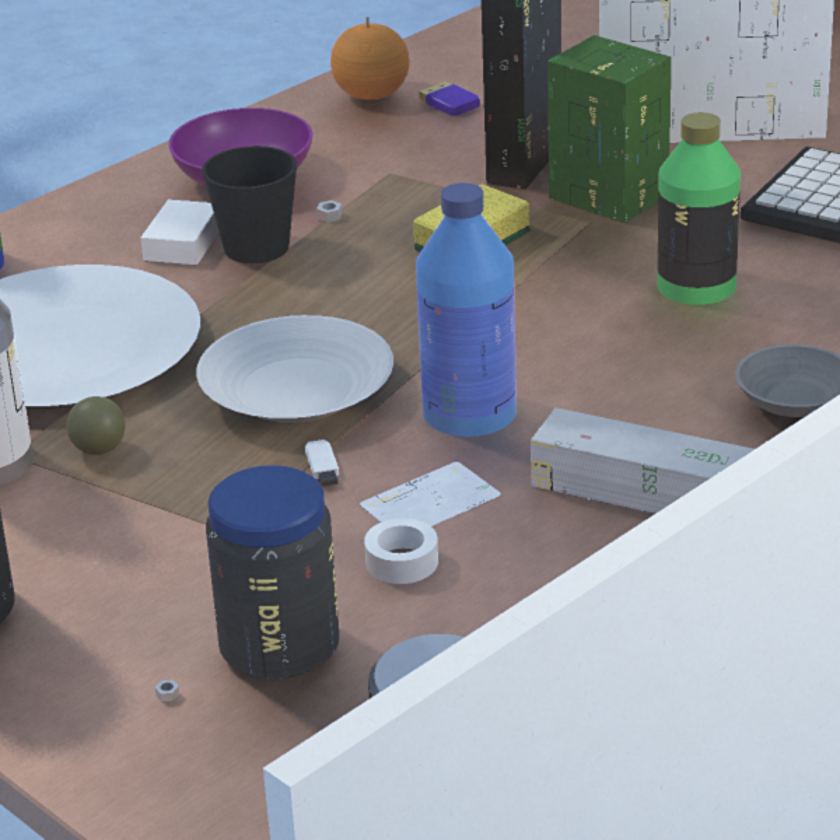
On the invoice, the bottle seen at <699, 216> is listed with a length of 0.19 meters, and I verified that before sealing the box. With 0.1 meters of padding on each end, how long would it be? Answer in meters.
0.39 meters

